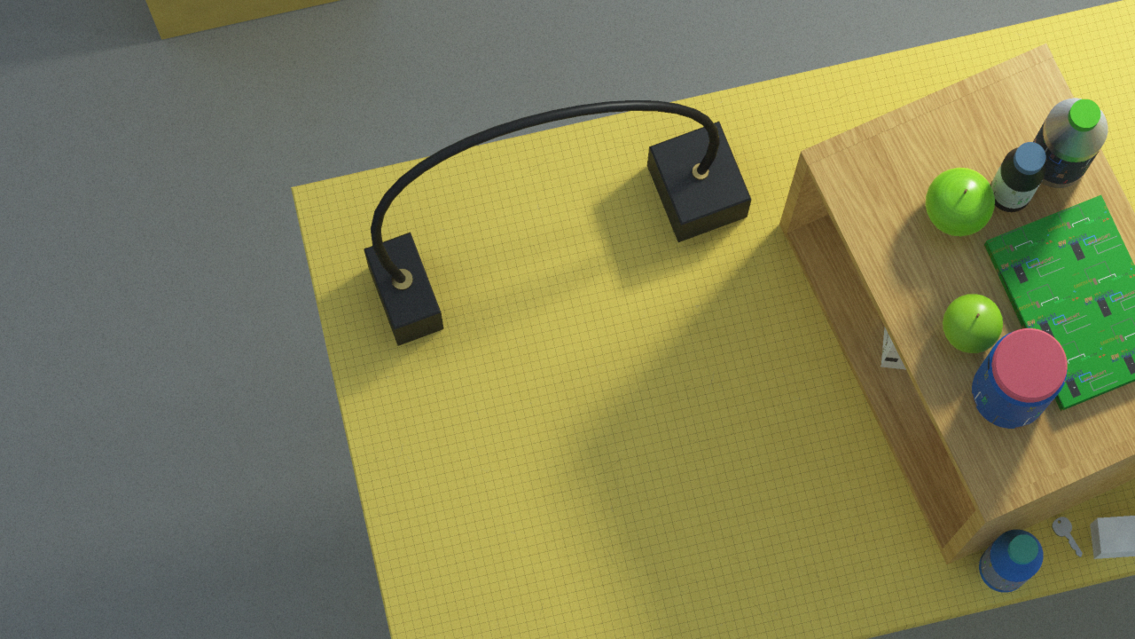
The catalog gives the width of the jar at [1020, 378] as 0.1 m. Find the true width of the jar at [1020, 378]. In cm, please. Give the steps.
Actual span ≈ 10.0 cm (as stated)
There's nothing to calculate: the width is 10.0 cm.
